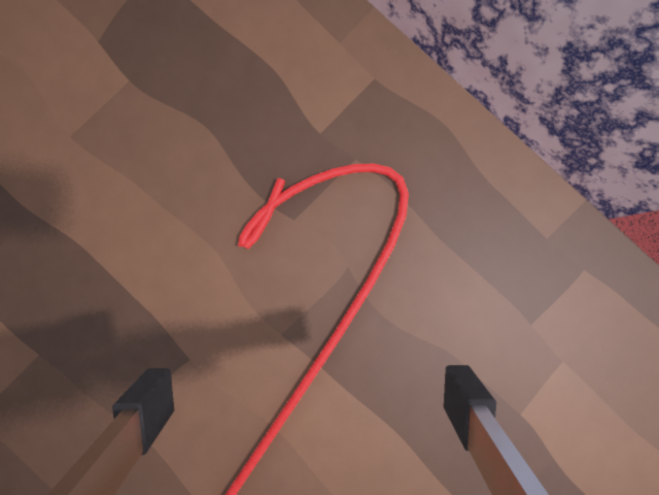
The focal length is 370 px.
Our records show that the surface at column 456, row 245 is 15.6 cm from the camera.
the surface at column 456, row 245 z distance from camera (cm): 15.6
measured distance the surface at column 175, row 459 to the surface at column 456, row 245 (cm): 14.4
